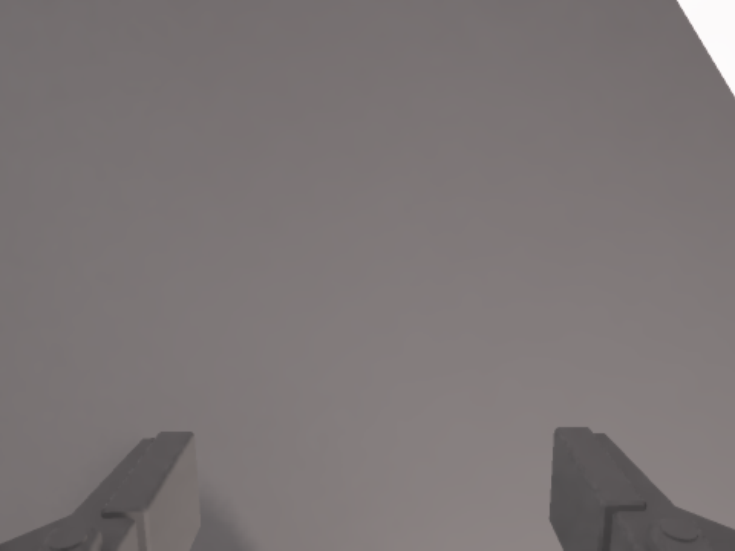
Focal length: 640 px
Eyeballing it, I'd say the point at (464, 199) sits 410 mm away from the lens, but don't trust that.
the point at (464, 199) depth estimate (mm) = 414
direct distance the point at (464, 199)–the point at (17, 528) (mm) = 303
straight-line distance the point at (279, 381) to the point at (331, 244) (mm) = 89
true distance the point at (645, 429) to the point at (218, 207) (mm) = 290
